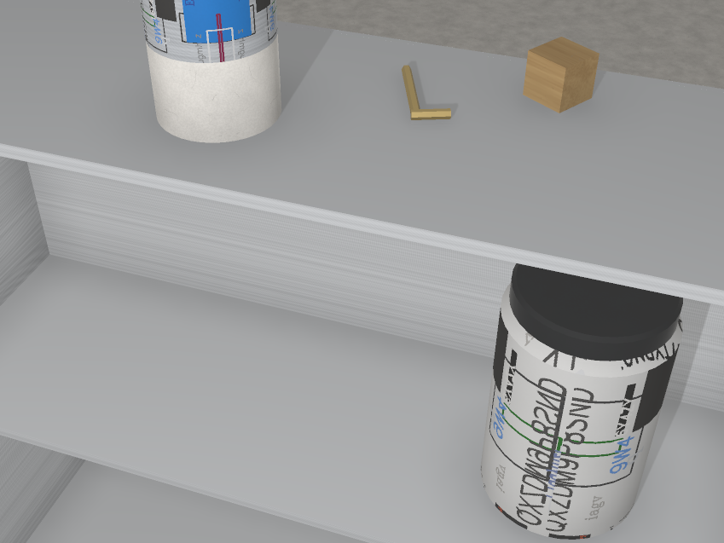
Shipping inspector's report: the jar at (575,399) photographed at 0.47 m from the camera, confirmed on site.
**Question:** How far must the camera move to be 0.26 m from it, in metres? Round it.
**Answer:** 0.21 m

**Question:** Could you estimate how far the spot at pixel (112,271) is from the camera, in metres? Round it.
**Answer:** about 0.72 m

